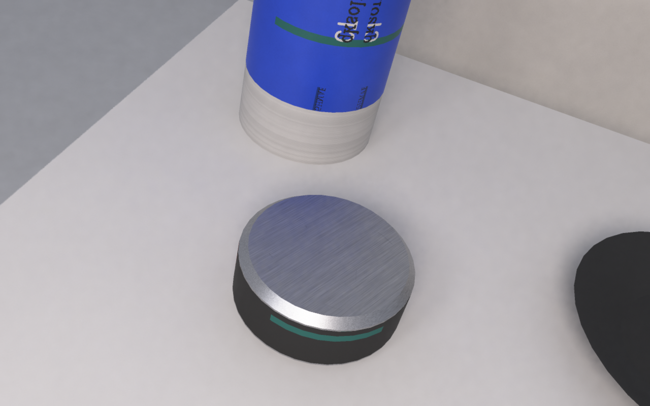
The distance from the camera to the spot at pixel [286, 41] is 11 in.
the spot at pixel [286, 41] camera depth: 11 in
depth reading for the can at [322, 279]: 9.1 in
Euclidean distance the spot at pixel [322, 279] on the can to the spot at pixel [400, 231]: 2.9 in
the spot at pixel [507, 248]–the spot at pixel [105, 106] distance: 41.2 in
